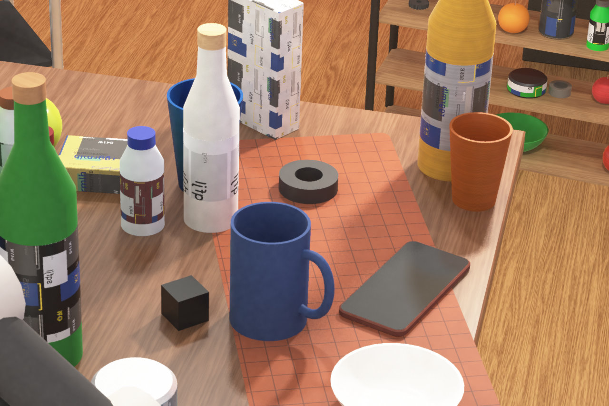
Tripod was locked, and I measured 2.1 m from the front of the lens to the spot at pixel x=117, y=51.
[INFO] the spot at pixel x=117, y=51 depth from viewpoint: 2.1 m.
